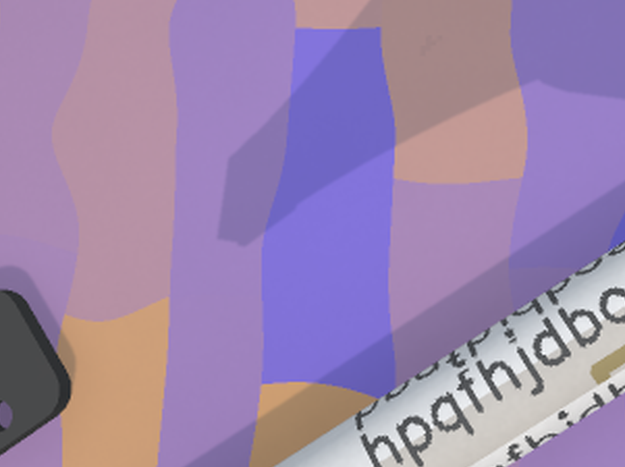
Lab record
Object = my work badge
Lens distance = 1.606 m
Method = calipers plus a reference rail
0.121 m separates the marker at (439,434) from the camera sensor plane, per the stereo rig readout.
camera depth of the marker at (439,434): 0.121 m
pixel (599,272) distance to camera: 0.121 m
